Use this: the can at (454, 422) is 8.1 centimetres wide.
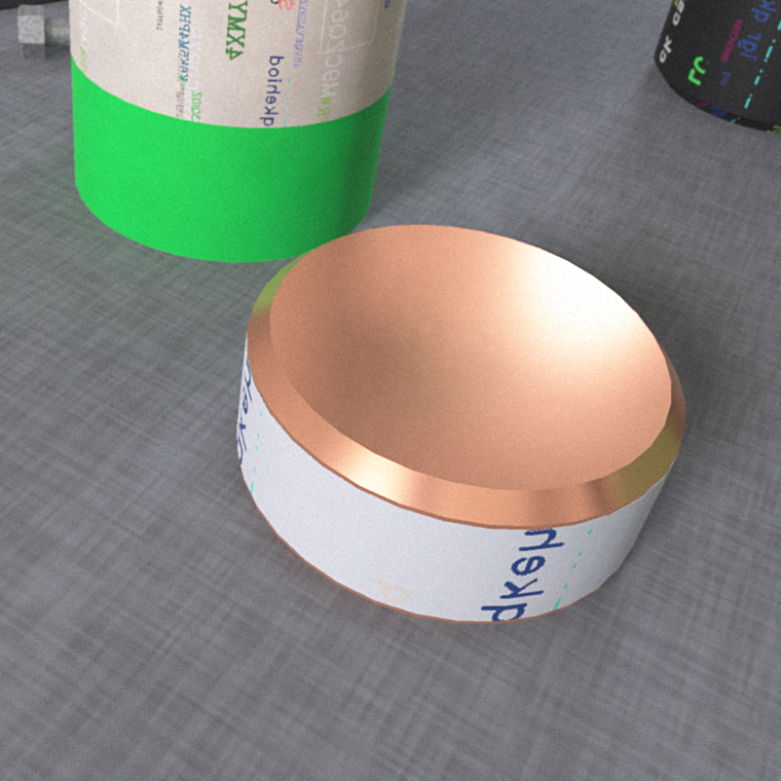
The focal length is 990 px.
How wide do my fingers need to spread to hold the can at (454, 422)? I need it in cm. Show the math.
Real size: about 8.1 cm, as given
So the width is 8.1 cm.
